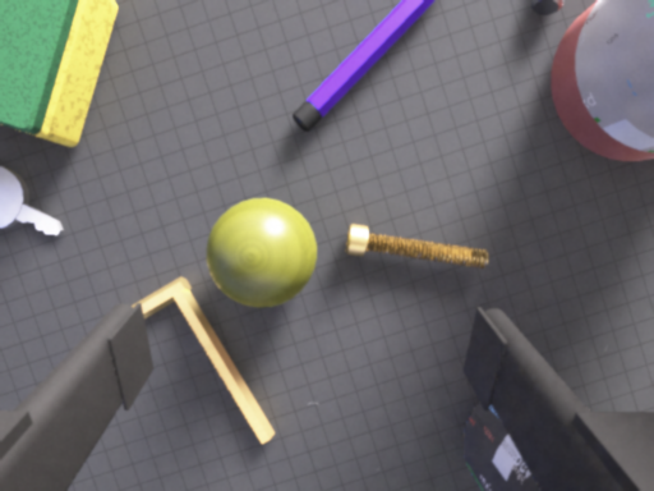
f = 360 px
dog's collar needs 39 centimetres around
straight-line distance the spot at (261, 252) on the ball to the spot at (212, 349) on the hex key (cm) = 6
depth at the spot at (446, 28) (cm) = 14.9
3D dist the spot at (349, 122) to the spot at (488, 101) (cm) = 5.9
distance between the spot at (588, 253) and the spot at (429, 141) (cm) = 8.2
